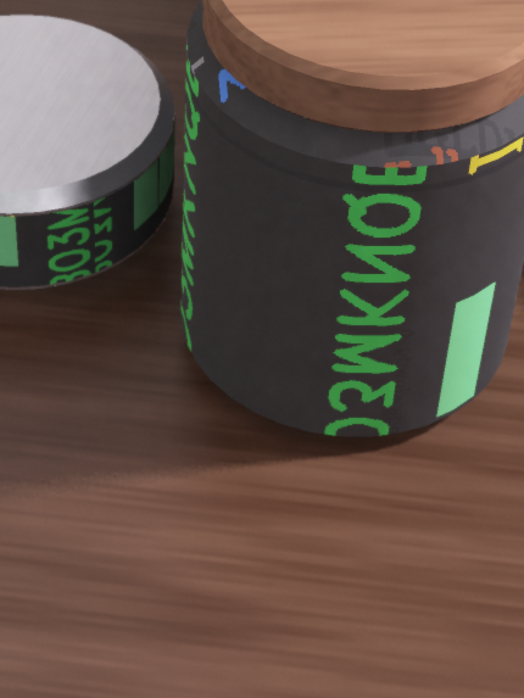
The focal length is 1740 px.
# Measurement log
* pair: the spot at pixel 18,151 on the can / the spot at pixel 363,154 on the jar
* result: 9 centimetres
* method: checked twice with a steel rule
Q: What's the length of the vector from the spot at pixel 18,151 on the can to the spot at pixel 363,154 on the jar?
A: 9 centimetres
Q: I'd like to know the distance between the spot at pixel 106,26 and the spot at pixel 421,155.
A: 16 centimetres
